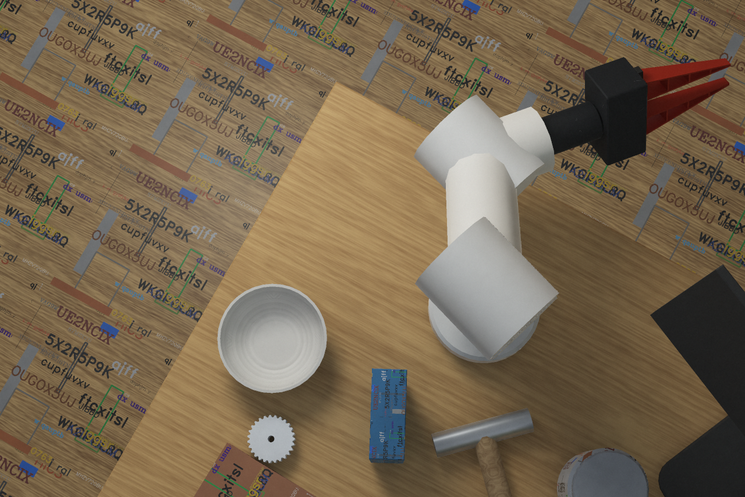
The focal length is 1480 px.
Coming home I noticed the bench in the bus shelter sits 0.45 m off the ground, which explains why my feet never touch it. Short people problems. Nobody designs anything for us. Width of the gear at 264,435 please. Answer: around 0.05 m
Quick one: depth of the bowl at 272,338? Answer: around 1.67 m
